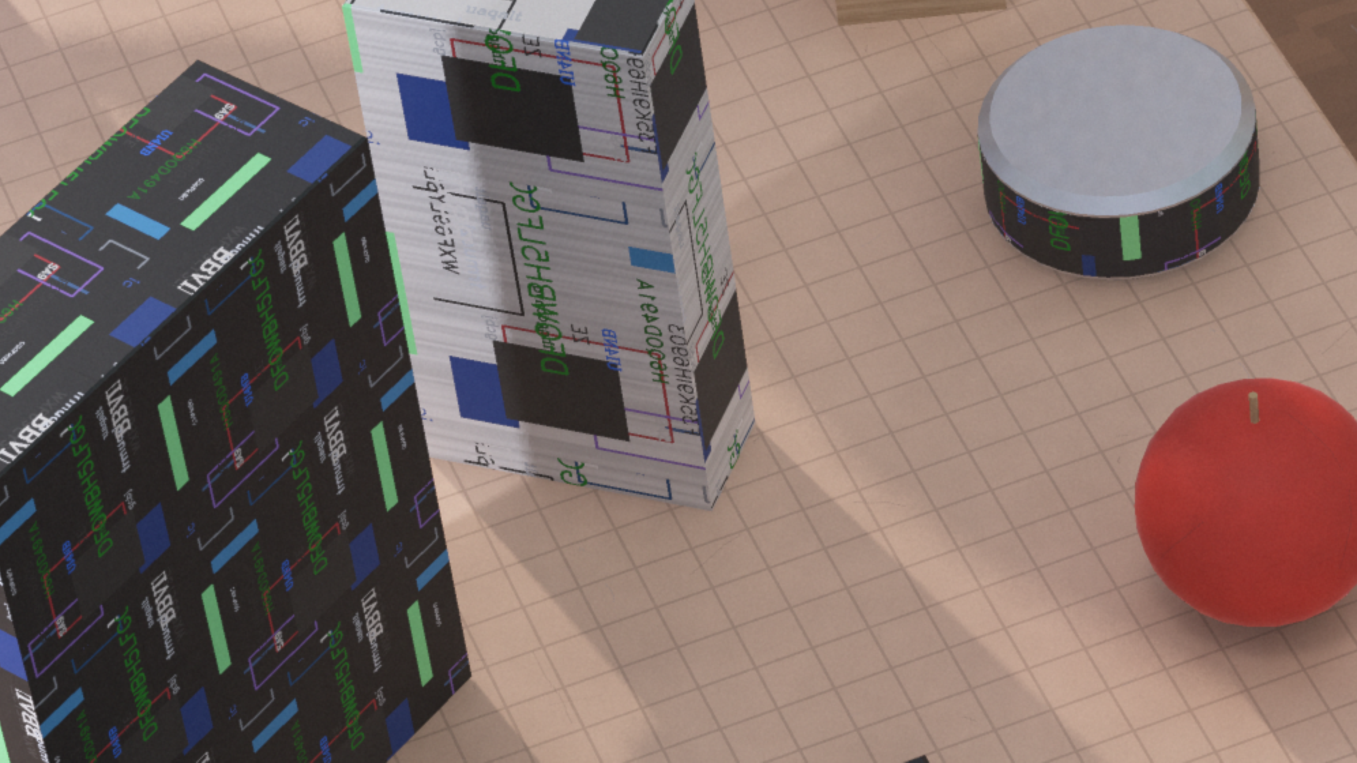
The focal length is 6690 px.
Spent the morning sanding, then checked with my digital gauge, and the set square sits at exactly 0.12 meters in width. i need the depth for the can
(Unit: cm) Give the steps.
Actual span ≈ 8.4 cm
Opposite edges: (981, 161), (1258, 143)
Span in the image = sqrt((1258 - 981)^2 + (161 - 143)^2) = 278 px
Depth = focal length * actual span / span in the image = 6690 * 8.4 / 278 = 202.1 cm
